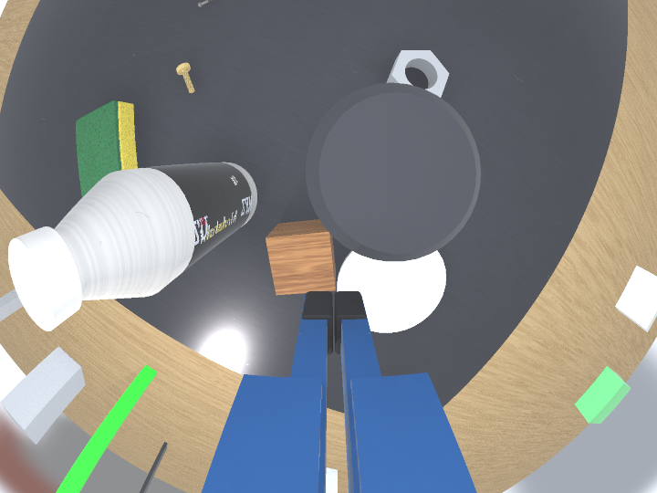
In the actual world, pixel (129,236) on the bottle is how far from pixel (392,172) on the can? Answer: Somewhere around 86 mm.
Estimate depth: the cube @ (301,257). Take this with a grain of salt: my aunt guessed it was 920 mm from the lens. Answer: It's about 174 mm away.
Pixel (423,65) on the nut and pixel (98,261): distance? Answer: Roughly 222 mm in a straight line.
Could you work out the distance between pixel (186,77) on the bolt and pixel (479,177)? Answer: roughly 220 mm
